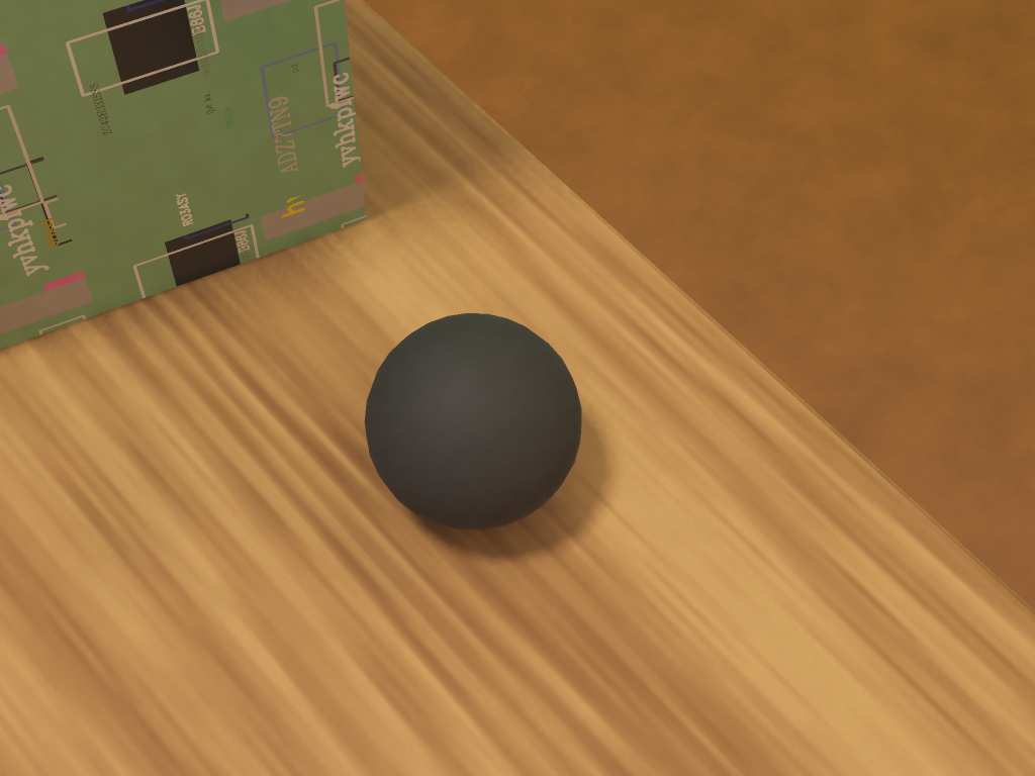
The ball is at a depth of 337 mm.
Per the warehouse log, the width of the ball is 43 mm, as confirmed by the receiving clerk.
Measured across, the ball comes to 43 mm.
